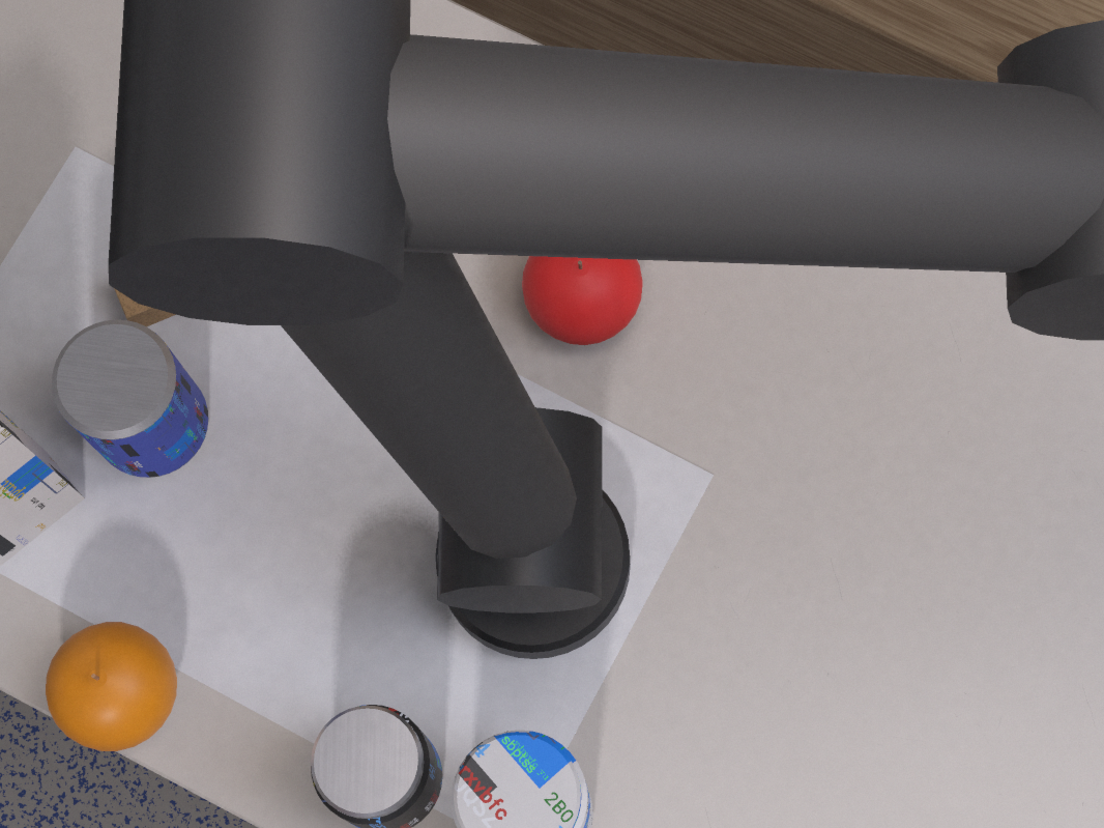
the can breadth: 7 centimetres.
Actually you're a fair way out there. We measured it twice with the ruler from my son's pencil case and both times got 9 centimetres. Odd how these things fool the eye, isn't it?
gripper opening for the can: 9 centimetres.
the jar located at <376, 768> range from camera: 165 centimetres.
